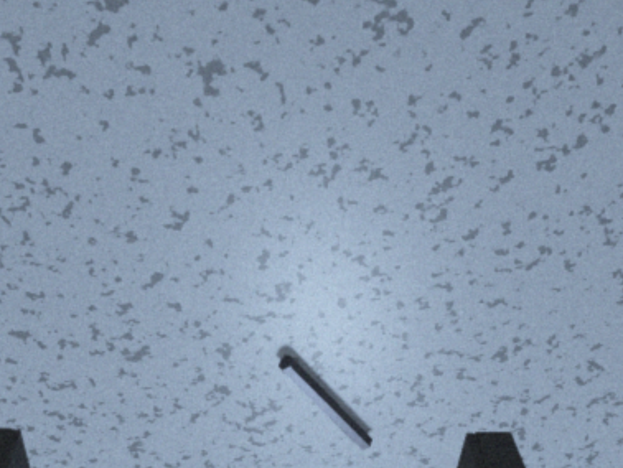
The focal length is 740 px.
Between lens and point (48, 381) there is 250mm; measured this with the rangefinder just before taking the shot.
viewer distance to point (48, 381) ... 250mm
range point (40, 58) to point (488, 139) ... 121mm
